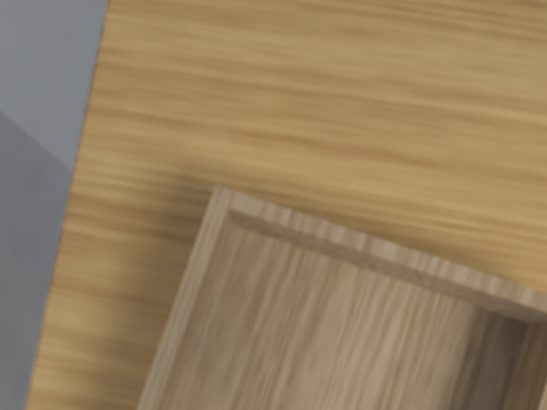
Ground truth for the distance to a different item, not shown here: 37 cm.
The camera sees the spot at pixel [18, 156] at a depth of 79 cm.
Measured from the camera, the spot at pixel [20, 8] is 117 cm away.
